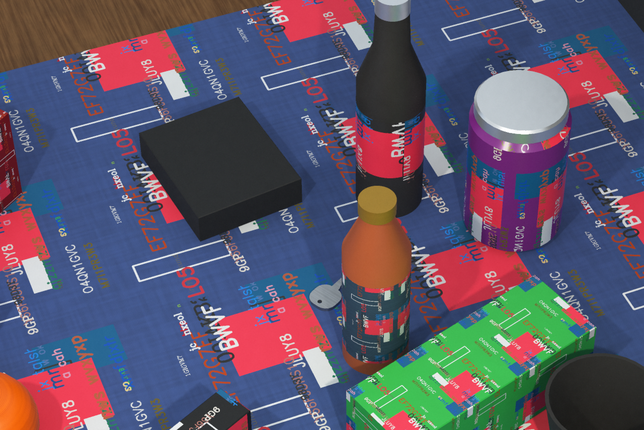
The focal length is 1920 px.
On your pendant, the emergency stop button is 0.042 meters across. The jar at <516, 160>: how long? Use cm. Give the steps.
Depth ≈ 164.5 cm
Edge pixels: (512, 250), (523, 70)
Size in pixels = √((523 − 512)² + (250 − 70)²) = 180 px
Real size = depth × size in pixels / focal length = 164.5 × 180 / 1920 = 15.4 cm
